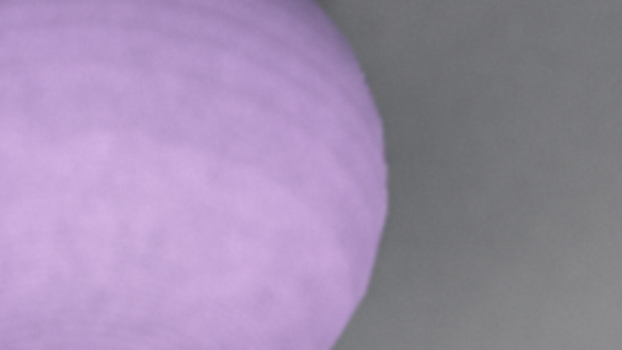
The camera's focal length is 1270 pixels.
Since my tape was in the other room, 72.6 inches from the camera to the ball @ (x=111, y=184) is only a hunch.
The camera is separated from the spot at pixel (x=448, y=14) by 6.1 inches.
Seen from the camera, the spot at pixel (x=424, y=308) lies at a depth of 8.1 inches.
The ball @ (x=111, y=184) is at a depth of 4.2 inches.
